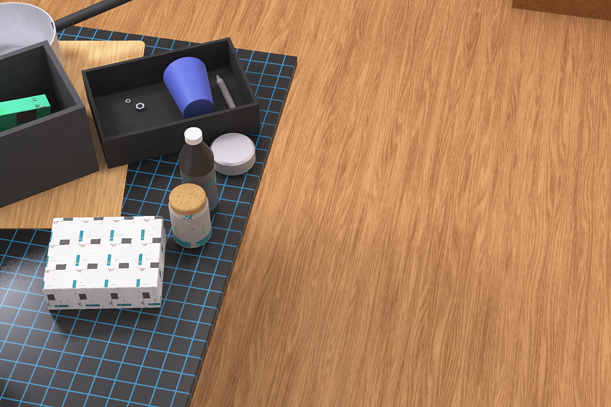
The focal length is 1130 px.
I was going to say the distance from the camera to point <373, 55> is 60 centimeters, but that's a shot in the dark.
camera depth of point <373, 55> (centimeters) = 341
